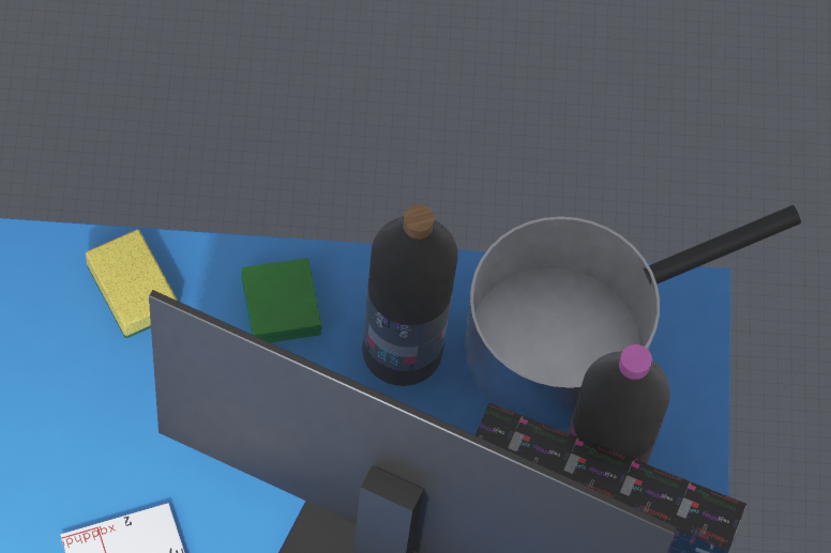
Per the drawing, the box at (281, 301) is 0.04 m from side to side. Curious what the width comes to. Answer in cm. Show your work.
True size ≈ 4.0 cm (as stated)
There's nothing to calculate: the width is 4.0 cm.
